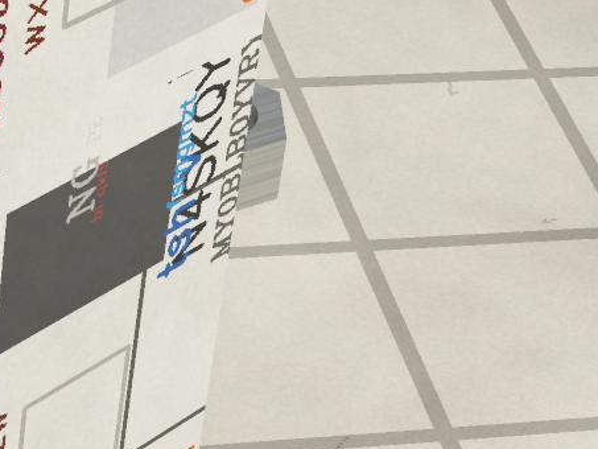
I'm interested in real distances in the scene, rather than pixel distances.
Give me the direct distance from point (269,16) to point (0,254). 7.9 in
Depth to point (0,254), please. 15.3 in
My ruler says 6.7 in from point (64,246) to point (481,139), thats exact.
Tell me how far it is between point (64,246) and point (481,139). 6.7 in
